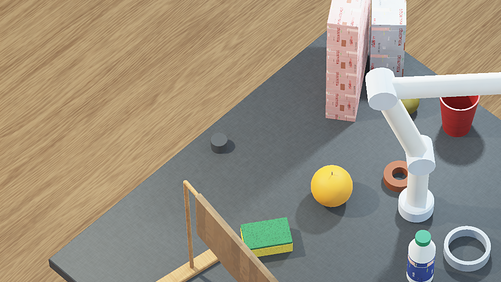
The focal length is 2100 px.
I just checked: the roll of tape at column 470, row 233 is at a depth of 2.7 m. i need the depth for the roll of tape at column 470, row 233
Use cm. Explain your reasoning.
Depth = 270.0 cm, as given
There's nothing to calculate: the depth is 270.0 cm.
